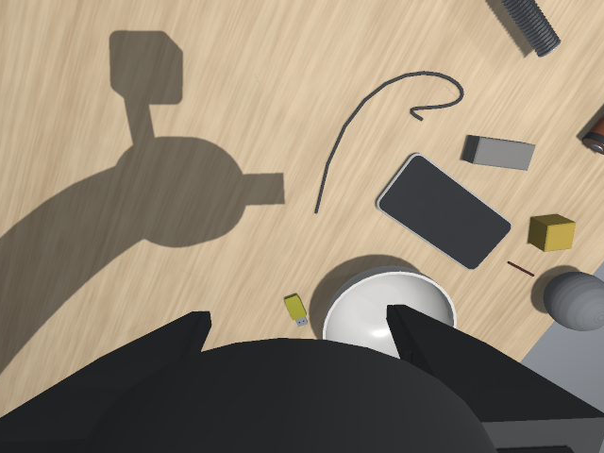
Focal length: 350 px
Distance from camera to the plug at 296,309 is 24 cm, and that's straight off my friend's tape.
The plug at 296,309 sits 24 cm from the camera.
